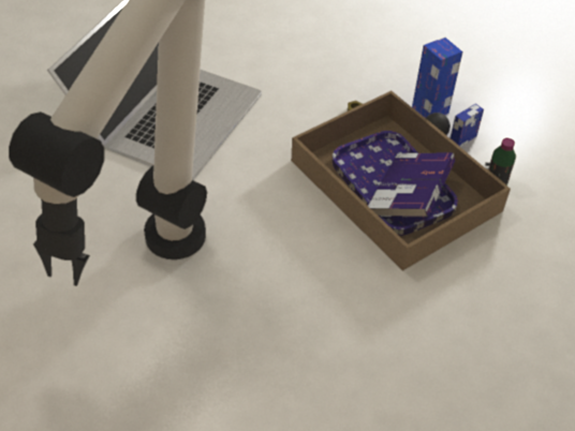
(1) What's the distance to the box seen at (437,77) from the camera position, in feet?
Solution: about 6.7 feet
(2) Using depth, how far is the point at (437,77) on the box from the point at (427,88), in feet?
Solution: about 0.2 feet
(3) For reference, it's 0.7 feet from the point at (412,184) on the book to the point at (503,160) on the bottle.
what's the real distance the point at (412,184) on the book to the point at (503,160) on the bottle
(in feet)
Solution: 0.7 feet
